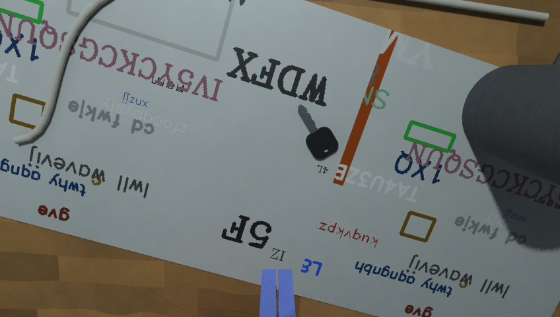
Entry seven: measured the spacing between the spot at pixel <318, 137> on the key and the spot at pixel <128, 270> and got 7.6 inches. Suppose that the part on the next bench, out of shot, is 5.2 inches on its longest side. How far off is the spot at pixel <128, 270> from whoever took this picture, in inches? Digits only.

12.3

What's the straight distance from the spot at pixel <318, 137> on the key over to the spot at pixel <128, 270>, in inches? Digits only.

7.6

